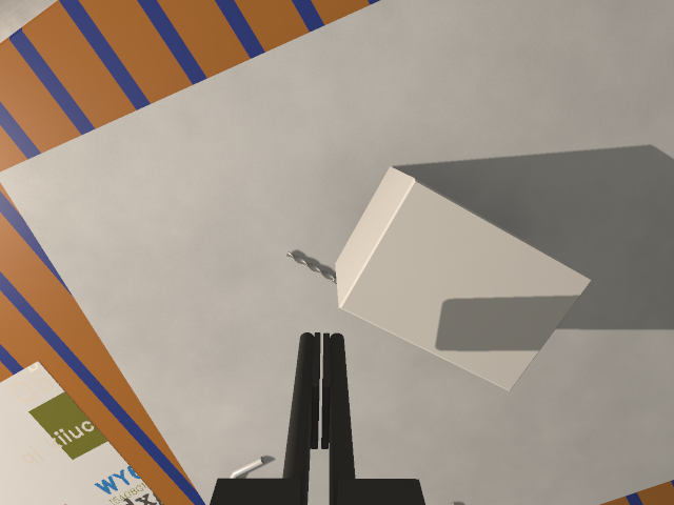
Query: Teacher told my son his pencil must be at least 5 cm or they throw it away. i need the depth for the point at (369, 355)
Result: Depth: 23.9 cm.
